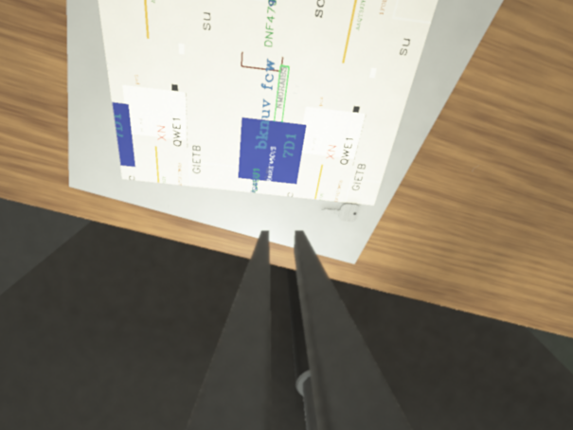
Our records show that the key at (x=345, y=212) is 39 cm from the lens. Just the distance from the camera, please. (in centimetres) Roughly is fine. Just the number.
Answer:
39
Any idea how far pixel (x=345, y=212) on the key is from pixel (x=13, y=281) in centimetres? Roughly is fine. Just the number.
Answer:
183
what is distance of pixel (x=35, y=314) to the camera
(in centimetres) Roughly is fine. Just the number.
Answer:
58
